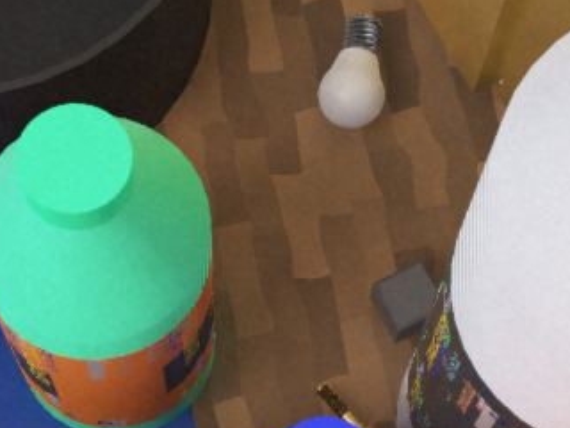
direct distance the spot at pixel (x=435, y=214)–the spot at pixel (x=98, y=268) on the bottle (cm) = 19.2
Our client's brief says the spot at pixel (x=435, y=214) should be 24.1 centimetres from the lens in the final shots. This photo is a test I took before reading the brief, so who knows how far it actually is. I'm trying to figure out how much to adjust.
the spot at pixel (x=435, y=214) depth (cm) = 61.8
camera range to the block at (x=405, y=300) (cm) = 58.7
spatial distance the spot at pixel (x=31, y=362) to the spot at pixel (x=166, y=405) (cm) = 6.3
